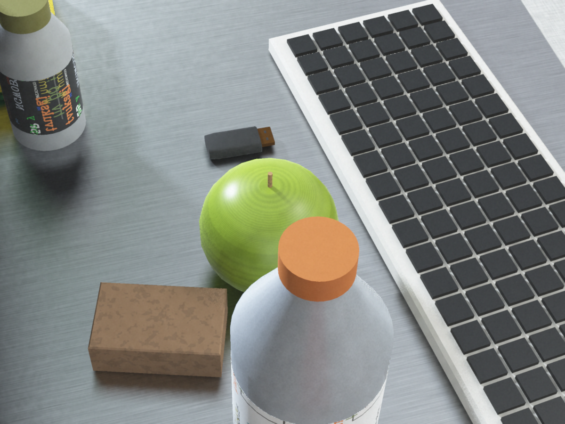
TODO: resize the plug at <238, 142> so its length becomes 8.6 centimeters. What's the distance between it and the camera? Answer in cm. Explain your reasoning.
True span ≈ 4.4 cm
Opposite edges: (206, 147), (272, 136)
Span in the image = √((272 − 206)² + (147 − 136)²) = 67 px
Focal length ≈ 1030 px
Distance = focal length × true span ÷ span in the image = 1030 × 4.4 ÷ 67 = 67.6 cm
